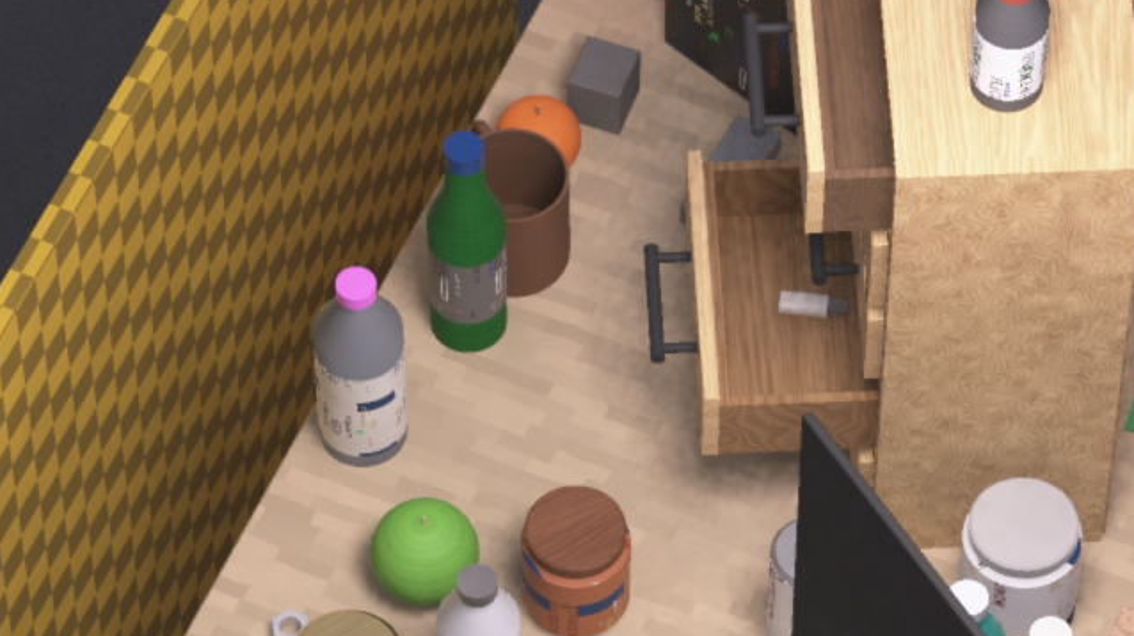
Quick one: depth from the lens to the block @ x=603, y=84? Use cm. 522 centimeters
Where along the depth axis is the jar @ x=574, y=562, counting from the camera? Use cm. 492 centimeters
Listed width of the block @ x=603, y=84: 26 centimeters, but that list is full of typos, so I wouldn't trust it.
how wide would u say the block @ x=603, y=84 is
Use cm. 6 centimeters
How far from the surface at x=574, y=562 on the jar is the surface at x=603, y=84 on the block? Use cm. 48 centimeters
